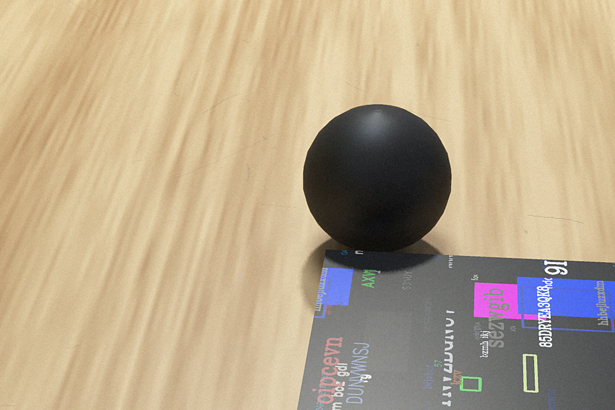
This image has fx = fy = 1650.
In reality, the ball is 0.04 metres wide.
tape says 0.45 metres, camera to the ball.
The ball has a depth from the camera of 0.45 metres.
